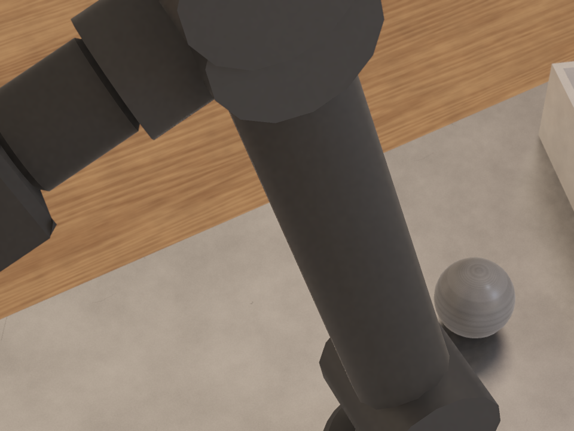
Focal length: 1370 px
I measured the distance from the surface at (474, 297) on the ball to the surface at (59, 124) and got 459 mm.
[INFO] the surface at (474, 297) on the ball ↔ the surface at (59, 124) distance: 459 mm.
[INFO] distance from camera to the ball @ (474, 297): 939 mm.
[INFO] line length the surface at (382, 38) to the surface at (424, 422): 1985 mm.
